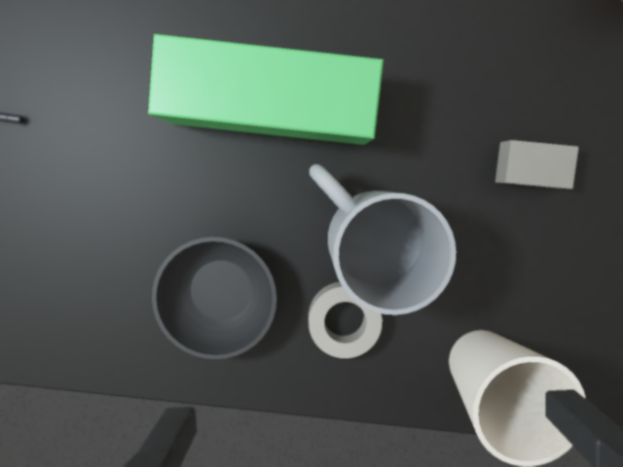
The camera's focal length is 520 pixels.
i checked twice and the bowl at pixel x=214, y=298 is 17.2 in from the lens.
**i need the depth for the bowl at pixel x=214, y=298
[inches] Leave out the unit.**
17.2

